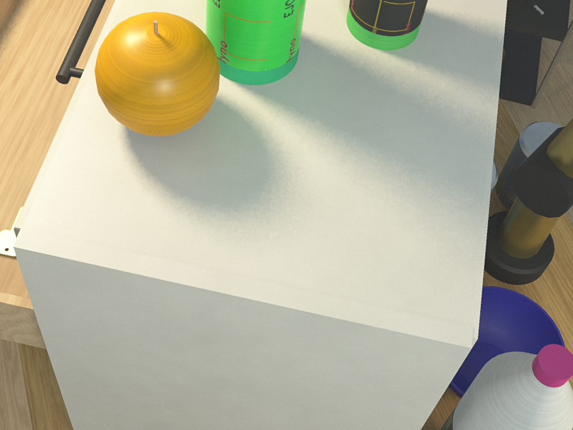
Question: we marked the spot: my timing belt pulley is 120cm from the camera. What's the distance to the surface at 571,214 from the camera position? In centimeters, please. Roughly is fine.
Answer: In camera coordinates, the surface at 571,214 has a depth of 215cm.

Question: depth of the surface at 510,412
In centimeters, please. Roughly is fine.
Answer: Seen from the camera, the surface at 510,412 lies at a depth of 72cm.

